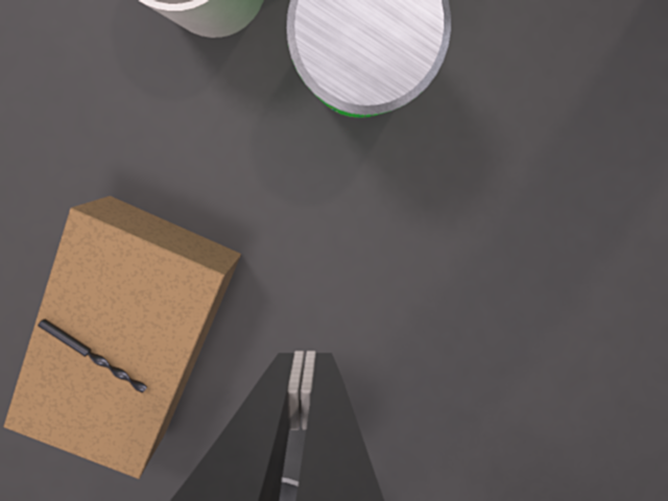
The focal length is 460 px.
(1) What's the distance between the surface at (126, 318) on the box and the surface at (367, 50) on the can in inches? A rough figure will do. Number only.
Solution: 9
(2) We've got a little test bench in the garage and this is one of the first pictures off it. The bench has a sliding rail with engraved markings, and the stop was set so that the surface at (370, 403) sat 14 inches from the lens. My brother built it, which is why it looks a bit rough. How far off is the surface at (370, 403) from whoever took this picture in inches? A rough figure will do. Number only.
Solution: 14
